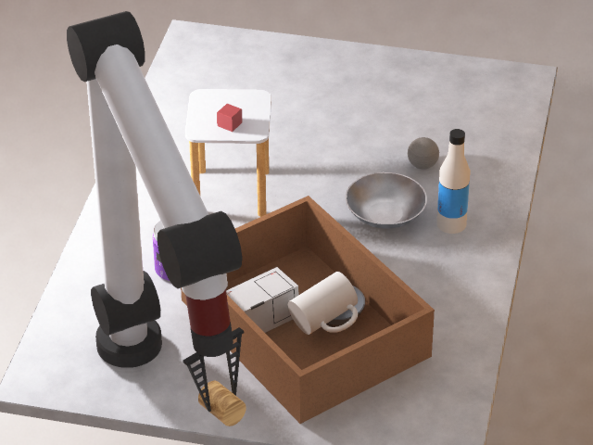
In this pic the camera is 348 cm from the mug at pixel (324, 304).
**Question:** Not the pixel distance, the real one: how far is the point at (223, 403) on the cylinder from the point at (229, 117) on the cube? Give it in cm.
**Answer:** 82 cm

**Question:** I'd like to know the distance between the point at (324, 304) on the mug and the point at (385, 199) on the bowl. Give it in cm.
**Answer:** Straight line: 45 cm.

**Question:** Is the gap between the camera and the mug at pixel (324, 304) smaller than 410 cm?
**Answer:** Yes

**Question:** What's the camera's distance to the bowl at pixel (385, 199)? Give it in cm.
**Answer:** The depth is 386 cm.

